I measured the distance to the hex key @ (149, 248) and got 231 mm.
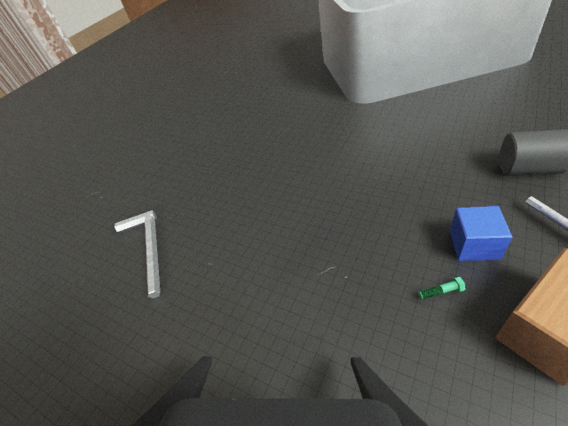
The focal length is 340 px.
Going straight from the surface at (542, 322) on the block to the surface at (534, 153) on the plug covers 118 mm.
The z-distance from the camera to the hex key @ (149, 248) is 231 mm.
